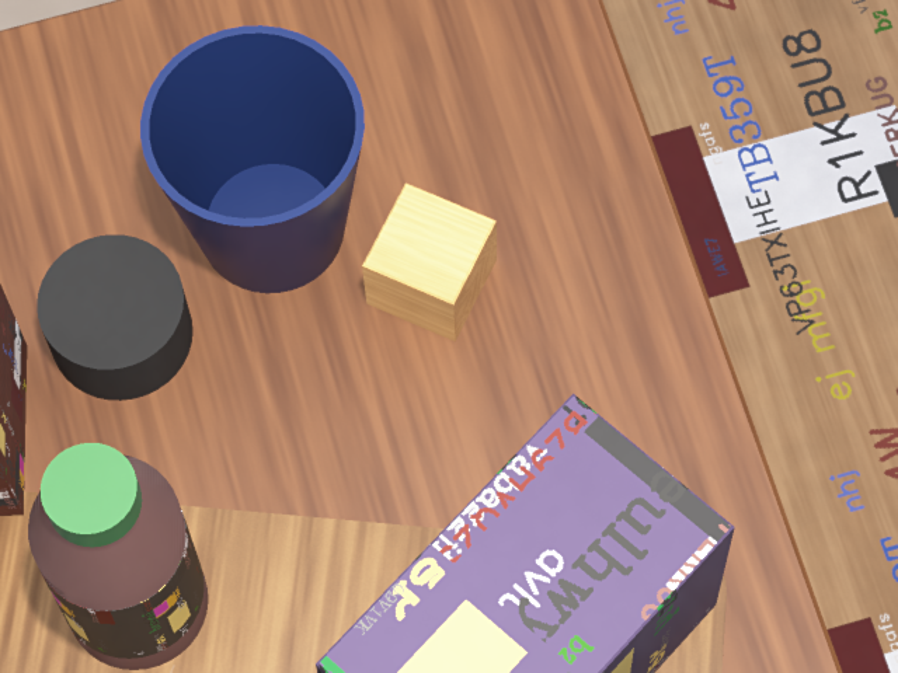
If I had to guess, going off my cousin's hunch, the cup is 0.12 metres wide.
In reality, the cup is 0.07 metres wide.
